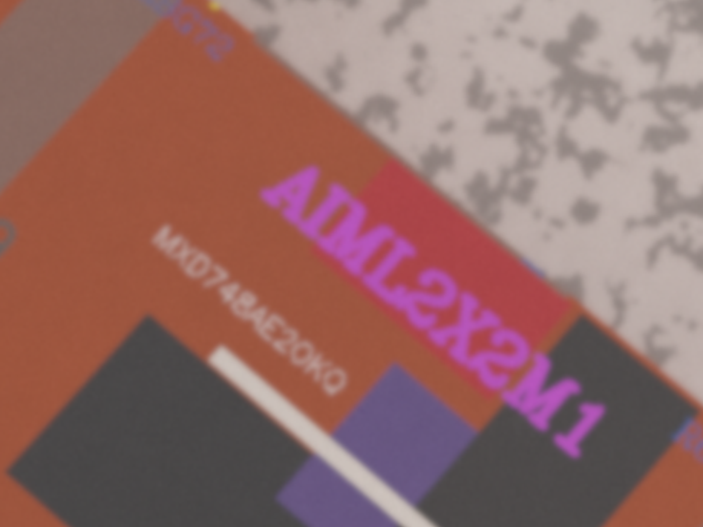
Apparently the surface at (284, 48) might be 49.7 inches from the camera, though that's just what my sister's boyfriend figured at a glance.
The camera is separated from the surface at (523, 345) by 11.3 inches.
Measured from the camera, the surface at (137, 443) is 11.2 inches away.
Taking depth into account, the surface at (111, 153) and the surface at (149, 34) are 0.5 inches apart.
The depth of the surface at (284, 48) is 14.2 inches.
